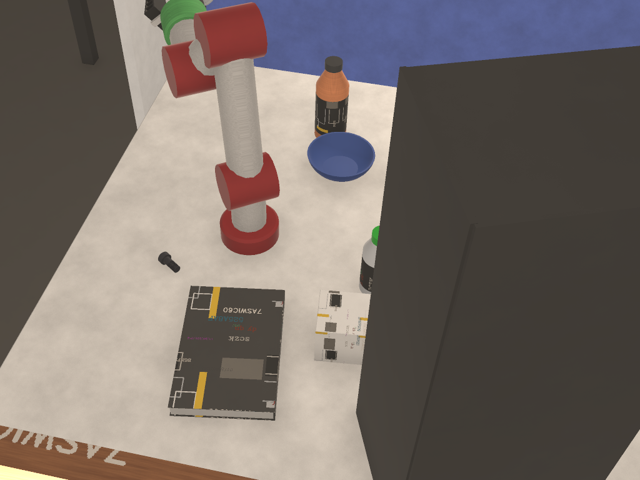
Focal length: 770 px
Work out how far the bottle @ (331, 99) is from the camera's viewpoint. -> 130cm
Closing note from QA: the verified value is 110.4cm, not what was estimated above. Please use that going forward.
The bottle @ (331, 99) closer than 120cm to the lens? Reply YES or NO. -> YES
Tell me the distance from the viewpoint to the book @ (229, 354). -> 88.2cm
